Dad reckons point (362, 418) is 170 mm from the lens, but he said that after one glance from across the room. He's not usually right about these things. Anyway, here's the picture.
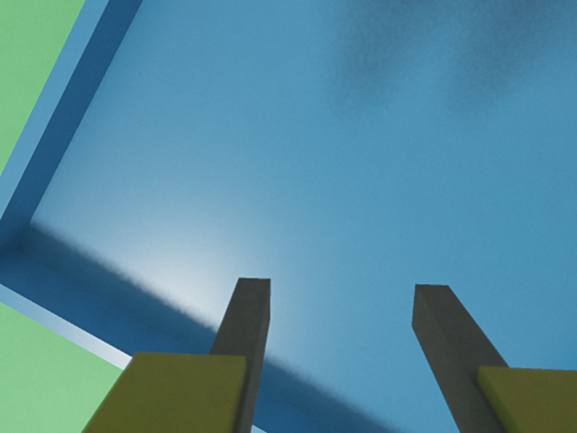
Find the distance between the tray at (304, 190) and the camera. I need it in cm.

21.2 cm

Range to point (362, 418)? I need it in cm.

23.6 cm

